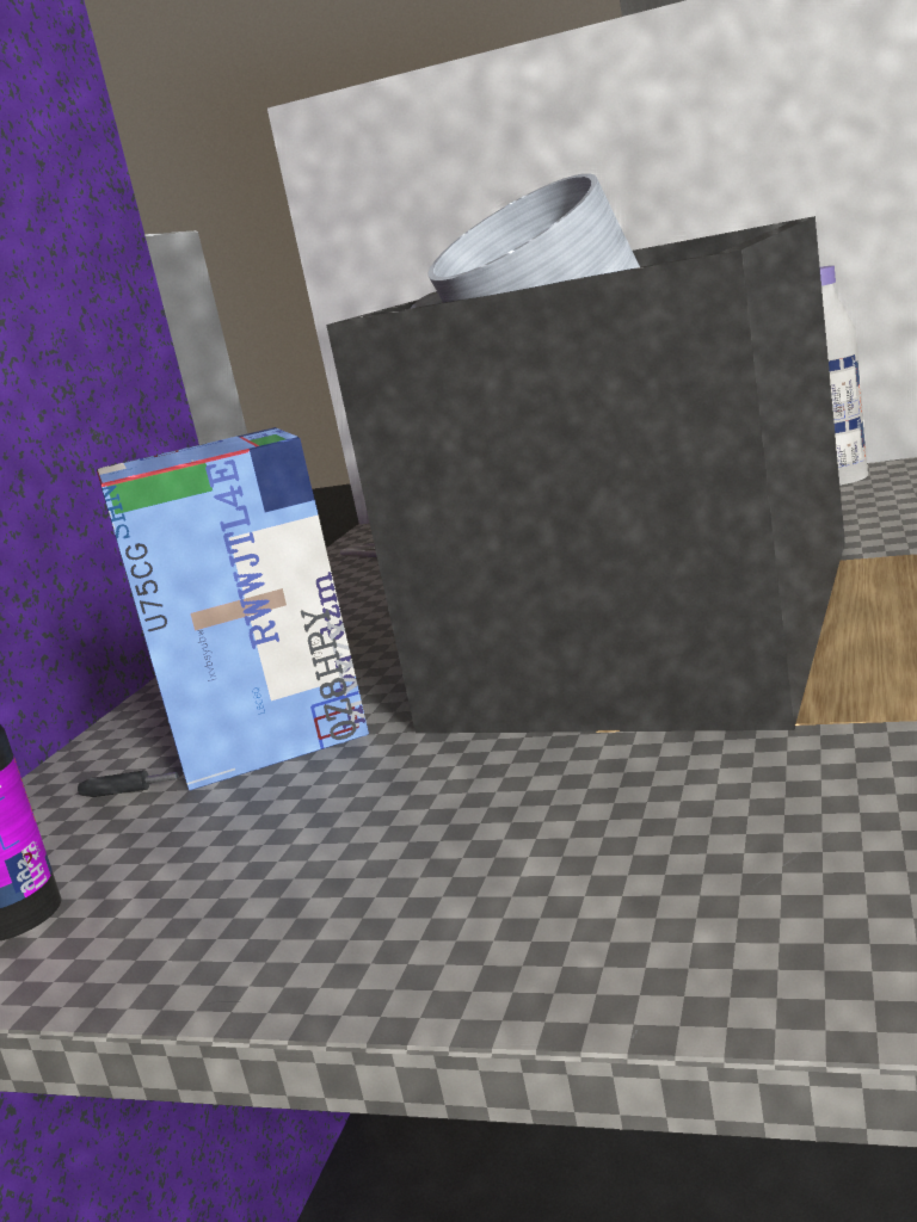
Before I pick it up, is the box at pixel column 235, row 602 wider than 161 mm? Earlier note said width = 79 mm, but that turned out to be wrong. nope
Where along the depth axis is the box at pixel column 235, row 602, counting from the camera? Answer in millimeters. 590 mm
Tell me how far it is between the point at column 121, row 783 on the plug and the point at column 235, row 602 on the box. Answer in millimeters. 120 mm
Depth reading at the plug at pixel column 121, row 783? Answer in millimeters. 613 mm
